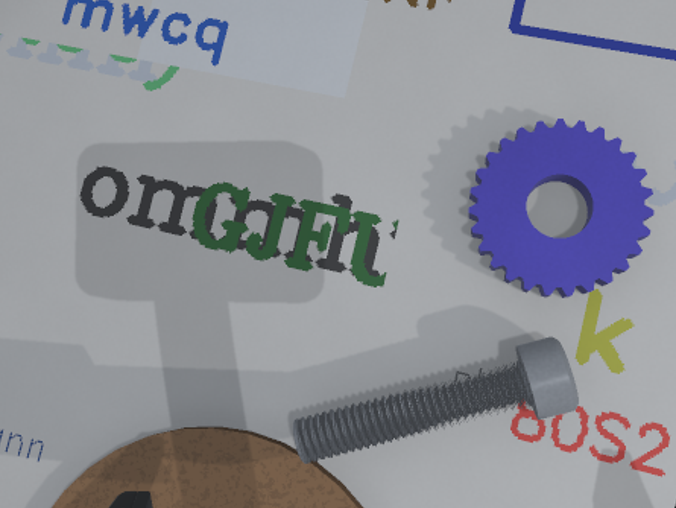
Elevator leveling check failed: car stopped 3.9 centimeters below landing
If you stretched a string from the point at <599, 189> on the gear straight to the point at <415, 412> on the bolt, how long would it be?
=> Close to 6 centimeters.
